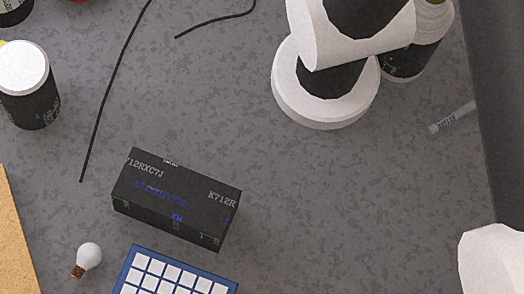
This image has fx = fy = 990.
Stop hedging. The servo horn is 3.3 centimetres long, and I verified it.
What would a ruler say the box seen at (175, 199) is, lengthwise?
~13.3 centimetres
